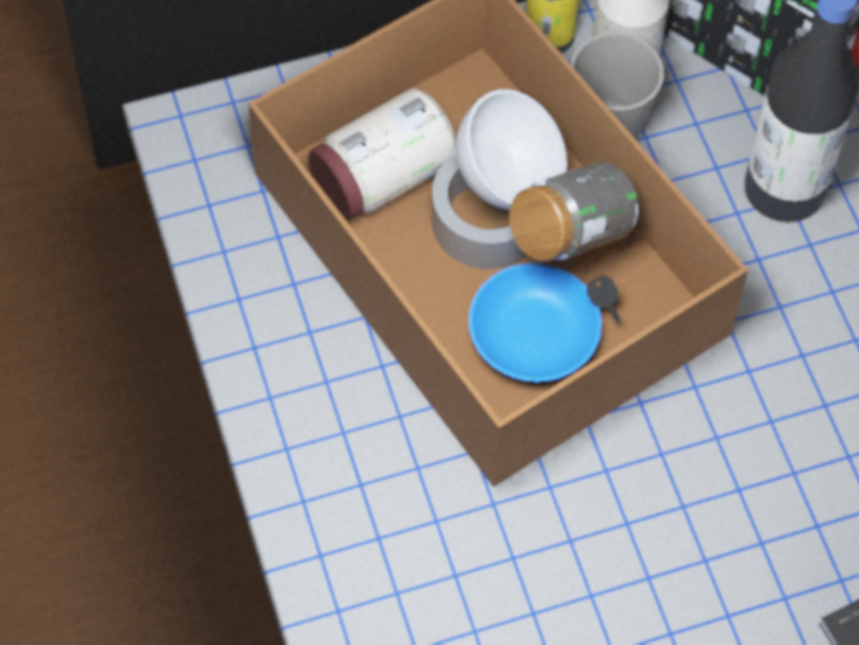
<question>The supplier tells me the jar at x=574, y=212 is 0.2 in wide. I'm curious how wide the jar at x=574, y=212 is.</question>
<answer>That 0.2 in doesn't fit this picture. I'd estimate 0.2ft.</answer>
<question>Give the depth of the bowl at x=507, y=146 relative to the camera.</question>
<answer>Approx. 6.8ft.</answer>
